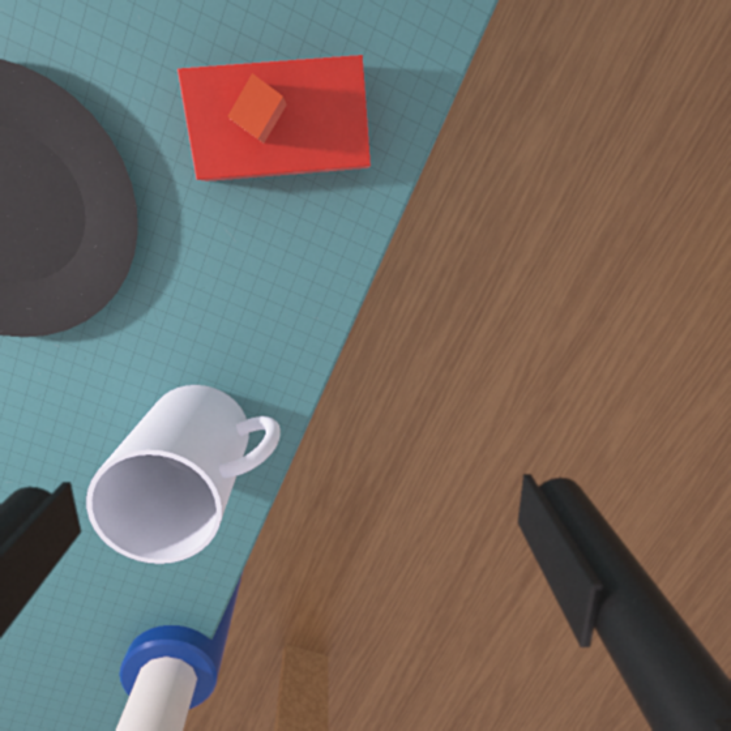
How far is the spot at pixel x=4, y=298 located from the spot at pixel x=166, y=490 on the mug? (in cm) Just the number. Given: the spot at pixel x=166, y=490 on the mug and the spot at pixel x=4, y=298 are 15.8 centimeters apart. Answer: 15.8
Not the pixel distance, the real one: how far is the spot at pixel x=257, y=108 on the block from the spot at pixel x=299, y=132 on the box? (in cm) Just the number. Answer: 3.2
